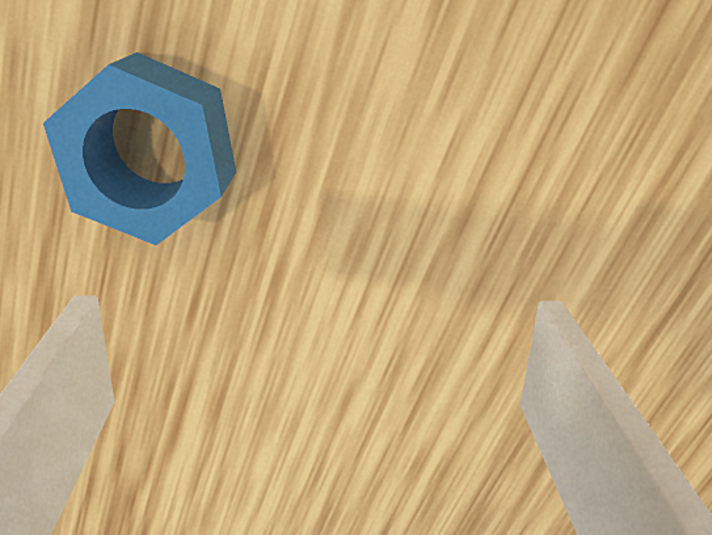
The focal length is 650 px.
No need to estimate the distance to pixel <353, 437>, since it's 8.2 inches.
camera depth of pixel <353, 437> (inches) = 8.2
